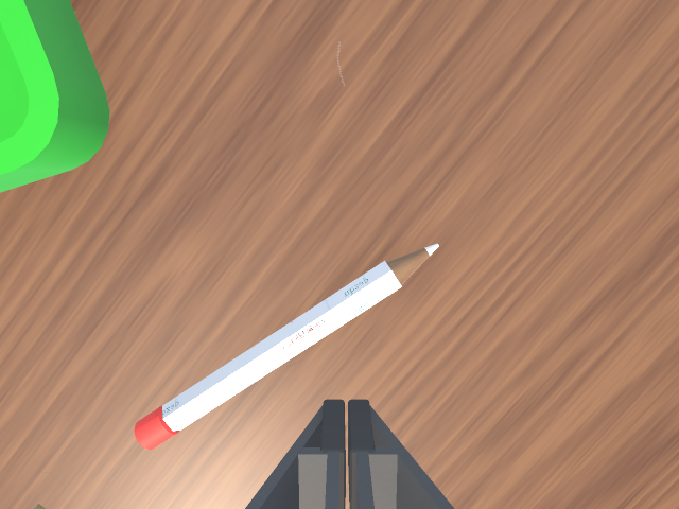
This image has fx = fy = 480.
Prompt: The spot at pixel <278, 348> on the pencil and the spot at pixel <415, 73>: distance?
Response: 0.095 meters

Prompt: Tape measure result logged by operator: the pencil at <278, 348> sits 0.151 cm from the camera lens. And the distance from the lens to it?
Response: Roughly 0.151 meters. The 0.151 cm figure must have the wrong number or unit.

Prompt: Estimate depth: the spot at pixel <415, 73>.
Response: 0.147 meters

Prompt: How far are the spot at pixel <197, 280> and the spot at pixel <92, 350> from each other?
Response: 0.042 meters

